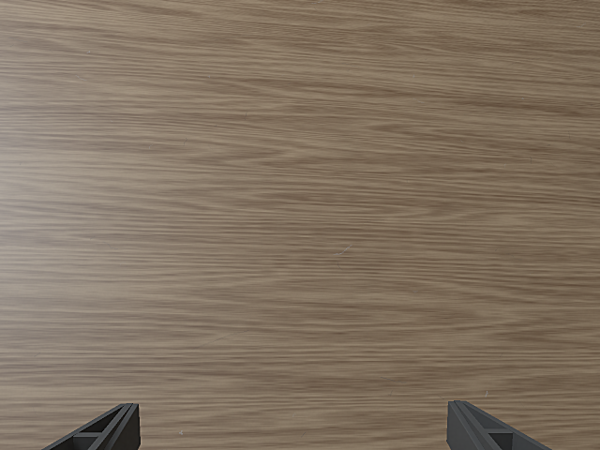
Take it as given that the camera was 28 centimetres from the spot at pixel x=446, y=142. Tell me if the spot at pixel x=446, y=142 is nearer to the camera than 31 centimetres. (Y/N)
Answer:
Y
